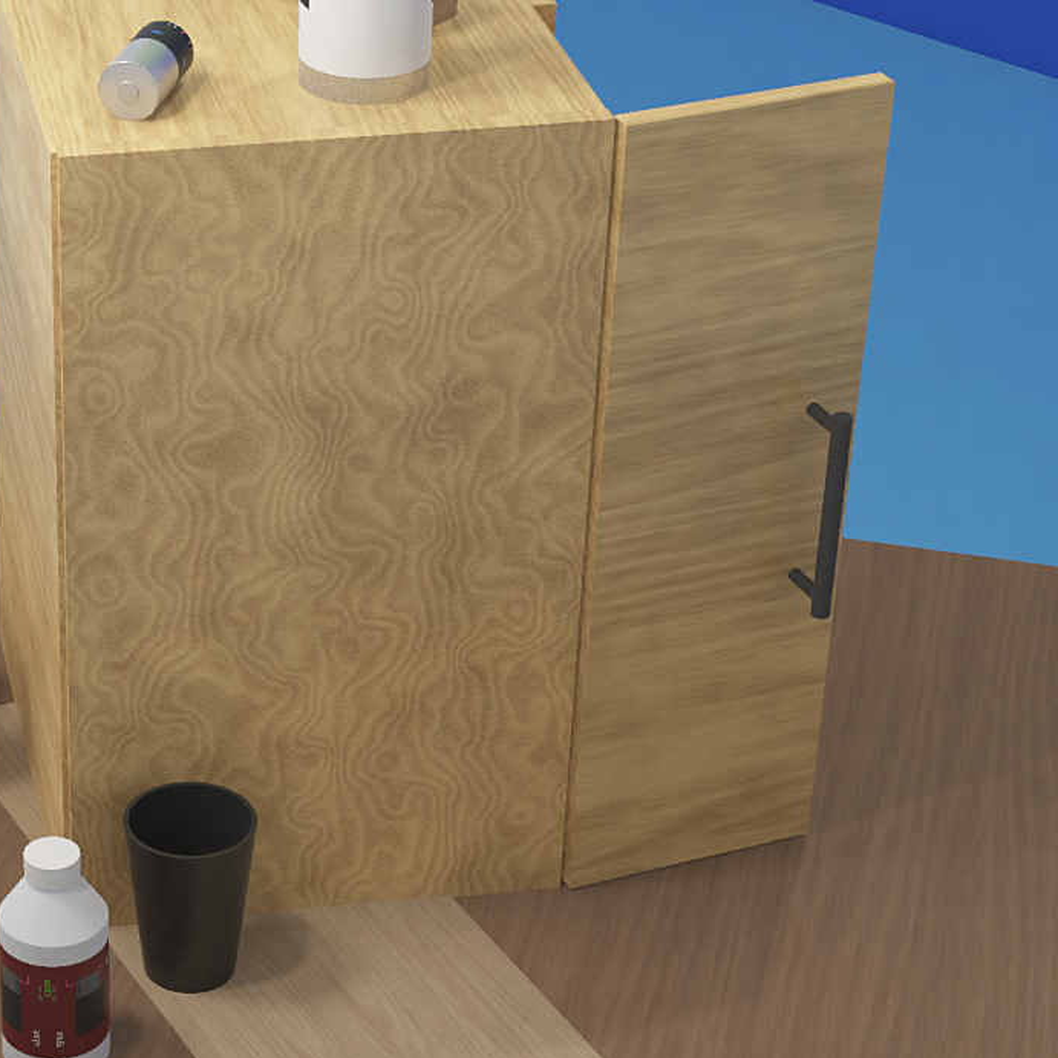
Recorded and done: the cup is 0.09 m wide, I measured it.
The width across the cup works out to 0.09 m.
